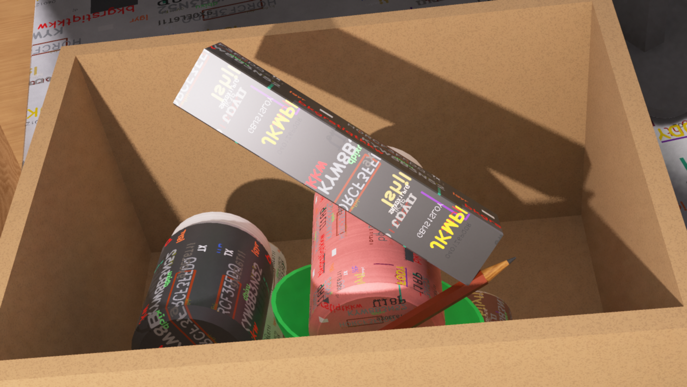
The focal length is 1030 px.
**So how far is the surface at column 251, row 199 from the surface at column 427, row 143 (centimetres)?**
The distance is about 16 centimetres.

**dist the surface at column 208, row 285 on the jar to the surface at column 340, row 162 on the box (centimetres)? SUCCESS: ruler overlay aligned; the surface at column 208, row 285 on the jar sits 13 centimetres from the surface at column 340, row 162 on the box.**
I get 13 centimetres.

